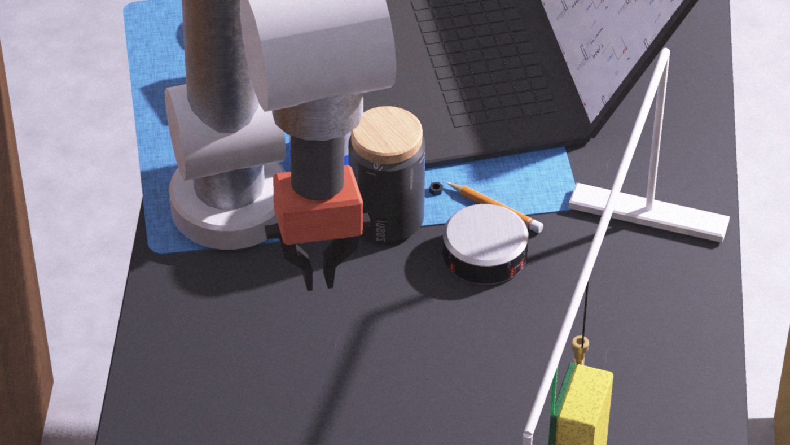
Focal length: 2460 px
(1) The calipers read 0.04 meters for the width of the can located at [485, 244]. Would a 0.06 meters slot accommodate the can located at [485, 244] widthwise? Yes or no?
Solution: Yes.
